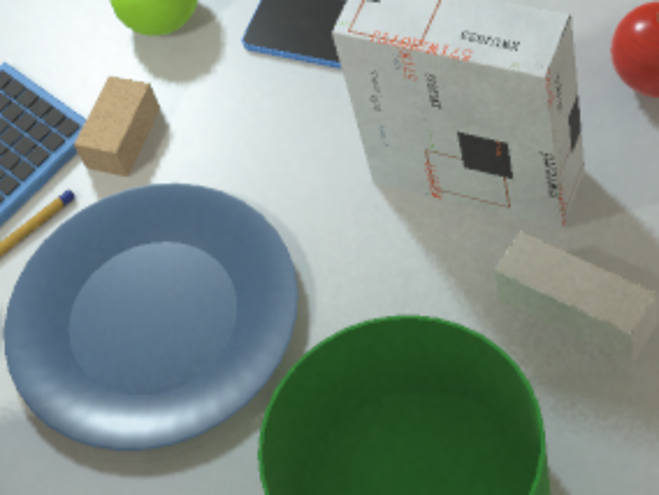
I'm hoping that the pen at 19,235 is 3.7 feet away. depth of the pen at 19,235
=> Estimated at 4.8 feet.
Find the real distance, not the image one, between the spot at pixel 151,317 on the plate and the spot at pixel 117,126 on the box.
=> I get 0.6 feet.
